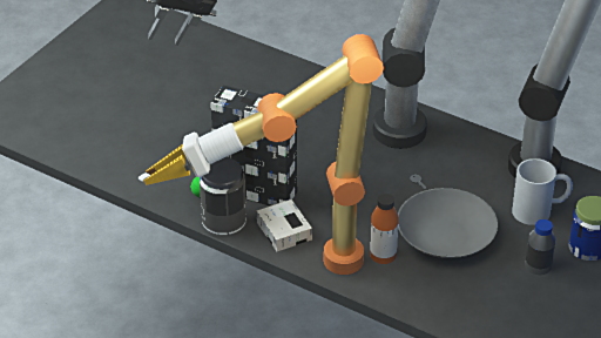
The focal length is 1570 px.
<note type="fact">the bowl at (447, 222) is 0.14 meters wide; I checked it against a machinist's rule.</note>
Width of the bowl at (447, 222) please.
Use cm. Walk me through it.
True size = 14.0 cm (given)
There's nothing to calculate: the width is 14.0 cm.
